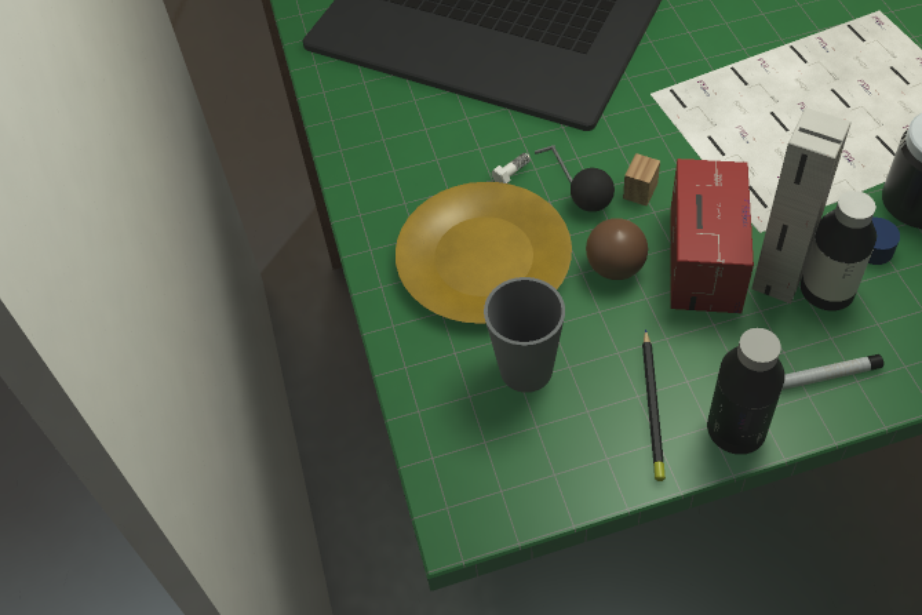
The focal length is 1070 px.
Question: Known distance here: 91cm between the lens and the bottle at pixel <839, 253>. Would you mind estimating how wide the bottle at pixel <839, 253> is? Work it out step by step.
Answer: Depth ≈ 91.0 cm (from the question)
Opposite edges: (813, 241), (869, 259)
Size in pixels = √((869 − 813)² + (259 − 241)²) = 59 px
True size = depth × size in pixels ÷ focal length = 91.0 × 59 ÷ 1070 = 5.0 cm
